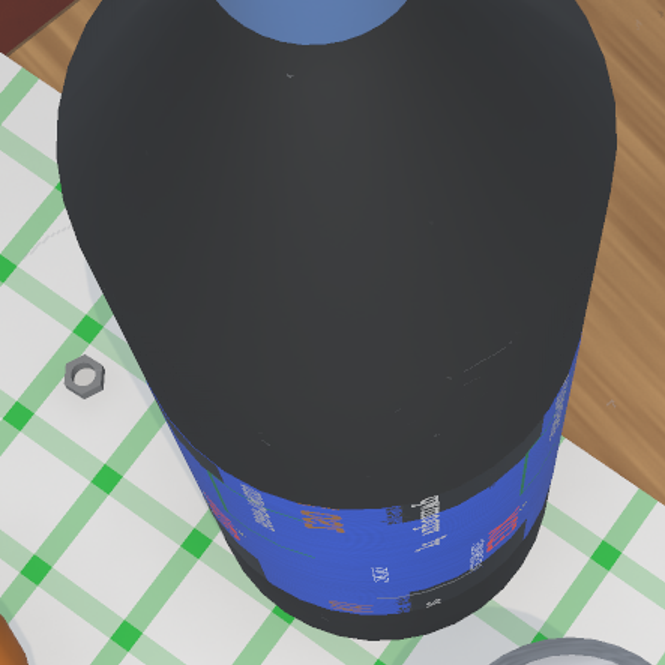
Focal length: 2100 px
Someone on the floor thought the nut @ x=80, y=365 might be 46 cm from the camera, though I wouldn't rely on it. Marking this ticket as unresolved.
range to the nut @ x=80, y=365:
55.7 cm
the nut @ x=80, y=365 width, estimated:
1.1 cm
